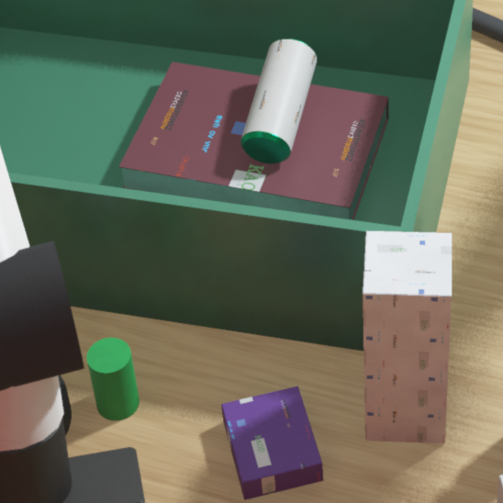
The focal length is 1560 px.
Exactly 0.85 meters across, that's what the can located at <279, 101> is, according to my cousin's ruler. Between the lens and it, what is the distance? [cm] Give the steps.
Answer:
0.85 meters can't be right, so I'll go by the picture.
Real span ≈ 5.1 cm
Edges: (255, 94), (303, 107)
Apparent span = √((303 - 255)² + (107 - 94)²) = 50 px
Distance from the camera = focal length · real span / apparent span = 1560 · 5.1 / 50 = 159.1 cm
